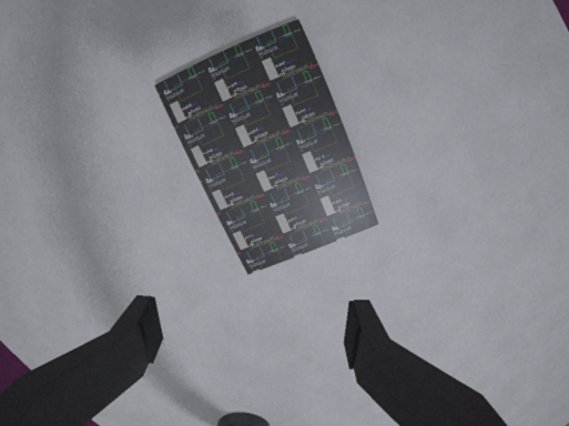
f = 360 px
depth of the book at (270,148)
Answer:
About 35.3 centimetres
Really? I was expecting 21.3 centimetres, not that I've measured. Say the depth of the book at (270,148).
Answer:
About 35.3 centimetres
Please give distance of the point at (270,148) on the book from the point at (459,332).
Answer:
About 37.2 centimetres
